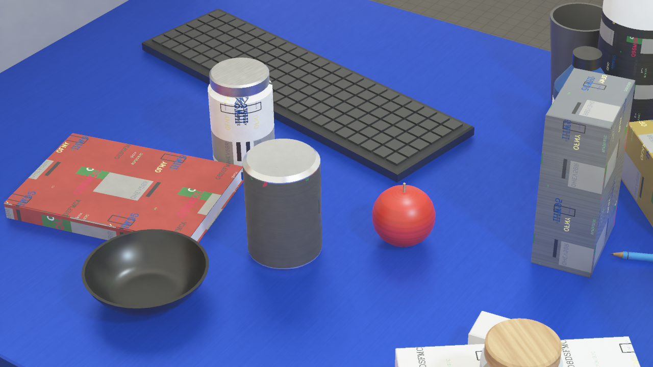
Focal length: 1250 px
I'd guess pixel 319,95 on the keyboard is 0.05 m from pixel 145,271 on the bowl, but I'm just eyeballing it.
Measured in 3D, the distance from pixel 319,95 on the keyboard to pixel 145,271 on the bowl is 0.35 m.
